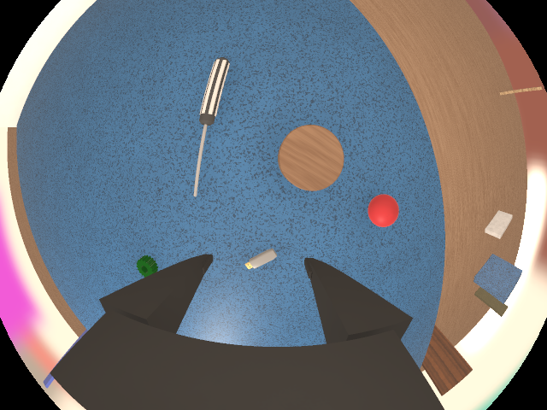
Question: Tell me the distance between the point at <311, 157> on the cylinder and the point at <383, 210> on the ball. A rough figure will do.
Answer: around 9cm

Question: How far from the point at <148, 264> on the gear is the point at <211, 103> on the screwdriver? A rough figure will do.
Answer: around 21cm

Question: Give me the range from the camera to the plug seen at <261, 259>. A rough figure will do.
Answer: around 20cm

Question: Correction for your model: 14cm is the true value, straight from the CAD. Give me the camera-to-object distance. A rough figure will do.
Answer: 14cm

